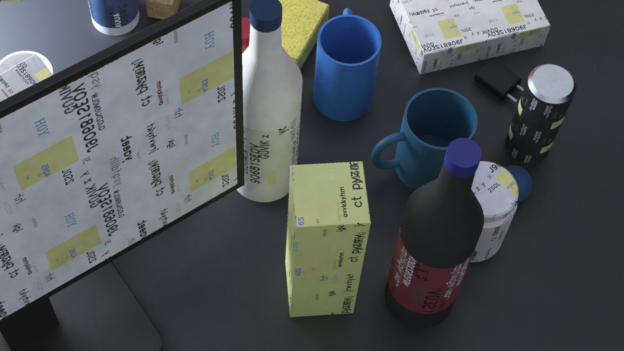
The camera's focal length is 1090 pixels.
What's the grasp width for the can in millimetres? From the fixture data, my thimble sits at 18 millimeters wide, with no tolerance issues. 52 mm
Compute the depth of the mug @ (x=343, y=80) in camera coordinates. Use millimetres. 1235 mm
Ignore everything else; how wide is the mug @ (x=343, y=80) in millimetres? 71 mm
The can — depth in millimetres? 1194 mm
